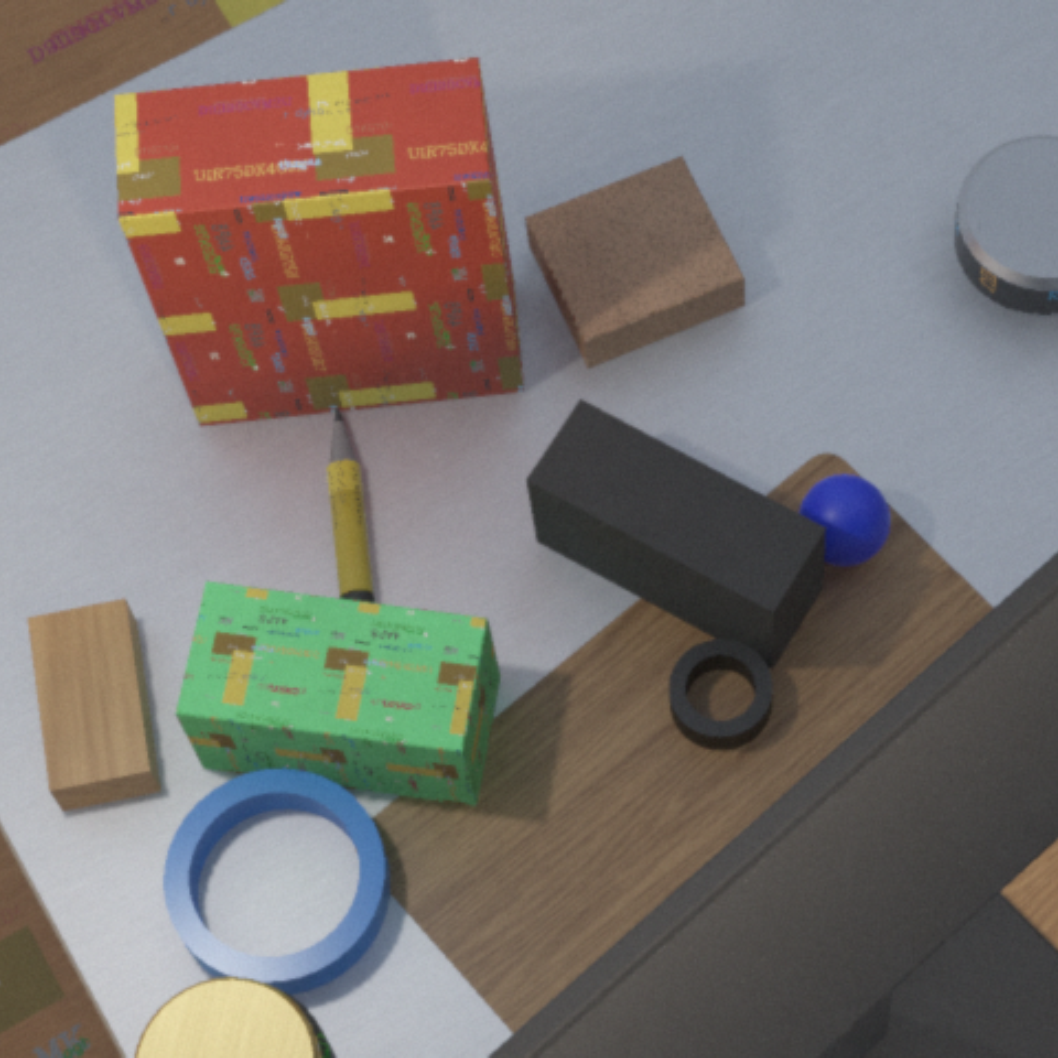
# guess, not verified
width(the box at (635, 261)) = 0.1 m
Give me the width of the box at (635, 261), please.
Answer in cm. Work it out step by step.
Distance ~ 146.3 cm
Edges: (551, 295), (717, 228)
Apparent span = sqrt((717 - 551)**2 + (295 - 228)**2) = 179 px
Focal length ~ 3030 px
Actual span = distance * apparent span / focal length = 146.3 * 179 / 3030 = 8.6 cm
